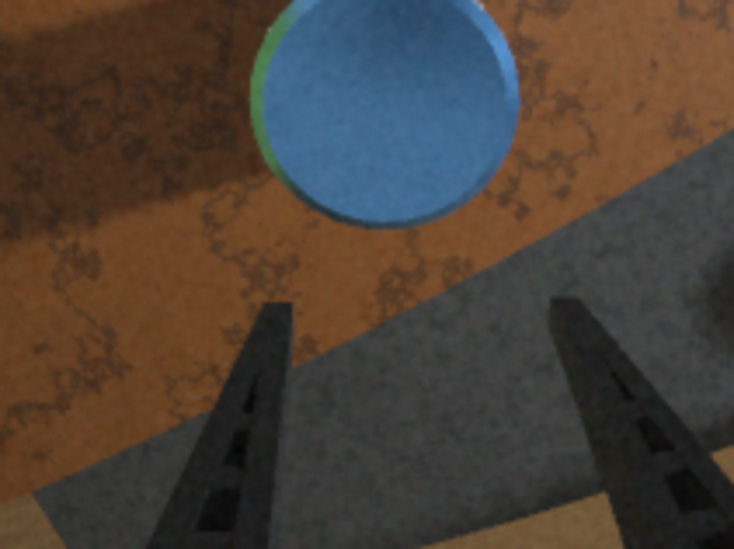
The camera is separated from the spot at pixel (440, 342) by 39 cm.
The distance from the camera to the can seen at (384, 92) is 23.6 cm.
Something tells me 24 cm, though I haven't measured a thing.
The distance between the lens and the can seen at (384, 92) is 23.6 cm.
